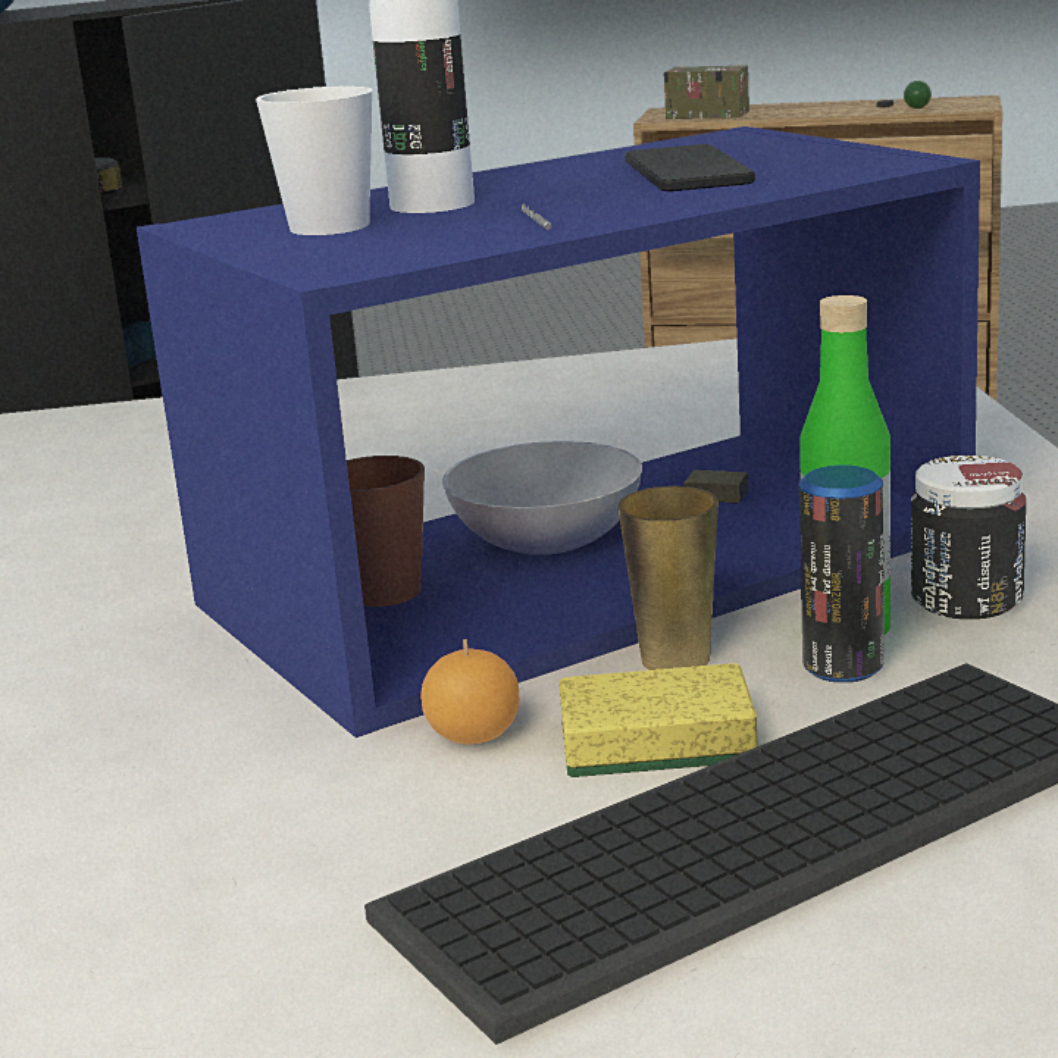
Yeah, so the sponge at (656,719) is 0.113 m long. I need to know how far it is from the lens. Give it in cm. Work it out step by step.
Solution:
Real span = 11.3 cm, as given
Edges: (564, 727), (754, 711)
Span in the image = sqrt((754 - 564)**2 + (727 - 711)**2) = 191 px
Focal length ~ 1770 px
Depth = focal length * real span / span in the image = 1770 * 11.3 / 191 = 104.7 cm
